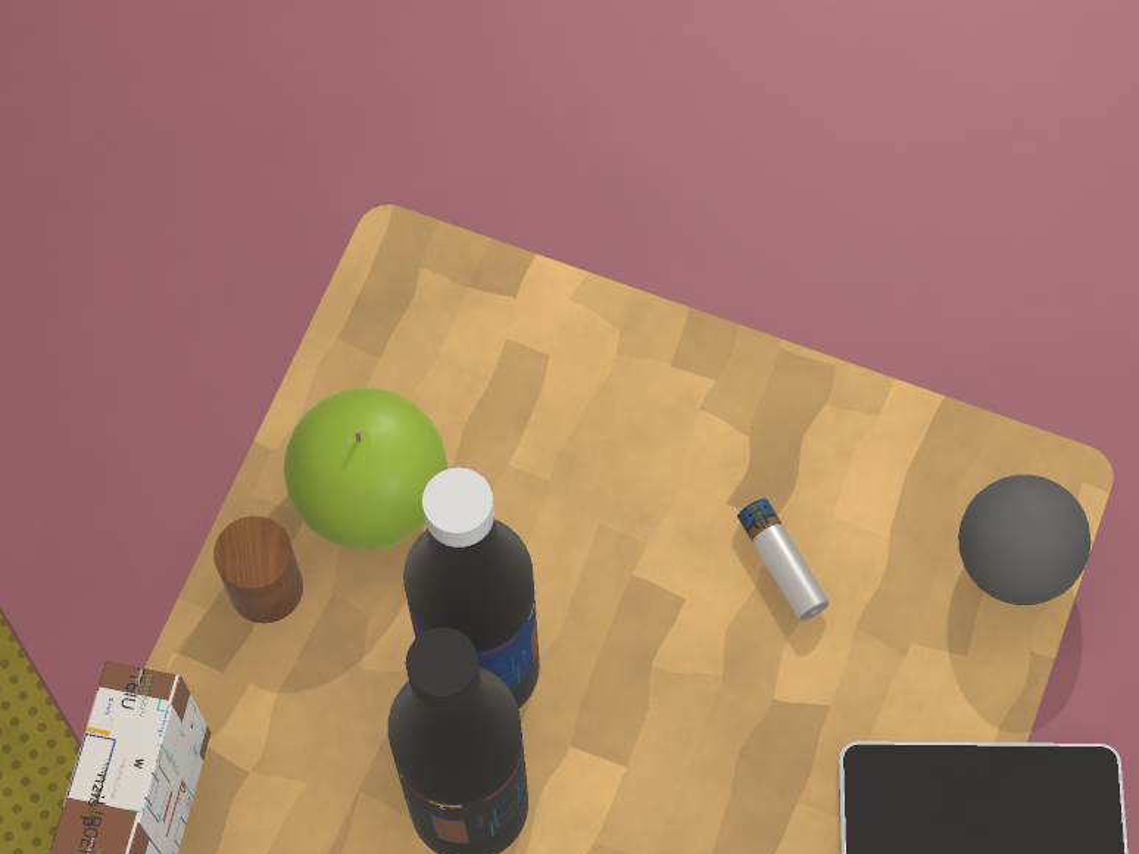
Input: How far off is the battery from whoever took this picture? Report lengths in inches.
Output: Around 48.9 in.
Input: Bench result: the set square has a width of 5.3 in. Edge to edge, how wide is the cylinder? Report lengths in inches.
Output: Around 1.5 in.
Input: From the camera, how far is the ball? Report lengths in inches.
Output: Around 47.2 in.
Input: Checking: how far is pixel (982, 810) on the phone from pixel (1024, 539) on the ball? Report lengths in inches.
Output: Around 5.4 in.
